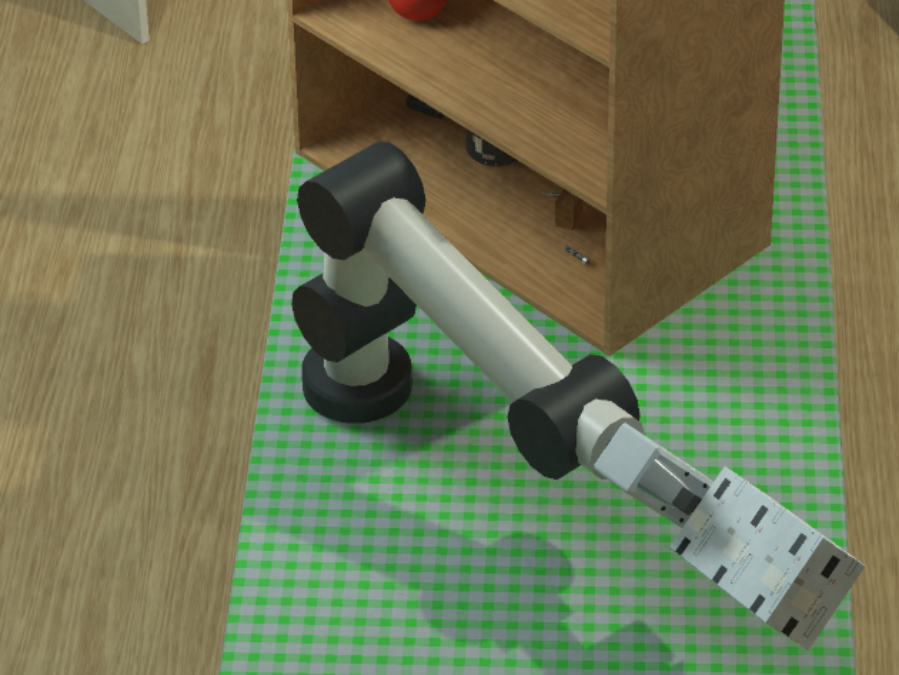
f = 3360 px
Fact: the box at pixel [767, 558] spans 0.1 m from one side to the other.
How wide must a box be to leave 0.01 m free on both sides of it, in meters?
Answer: 0.12 m
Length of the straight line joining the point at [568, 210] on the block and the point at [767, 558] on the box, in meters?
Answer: Around 0.83 m
